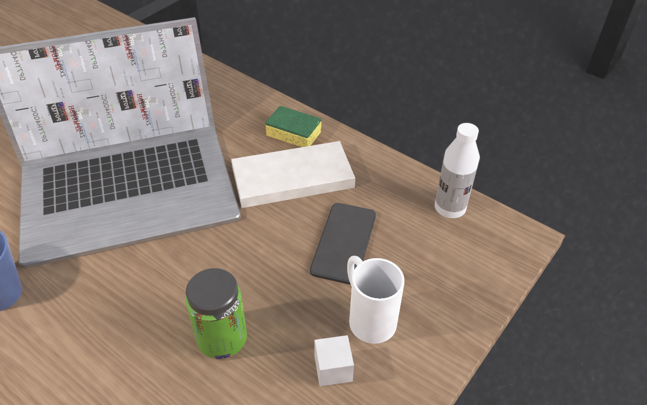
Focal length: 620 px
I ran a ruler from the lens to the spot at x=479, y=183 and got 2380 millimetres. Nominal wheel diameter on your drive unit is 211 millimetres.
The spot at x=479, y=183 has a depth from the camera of 2380 millimetres.
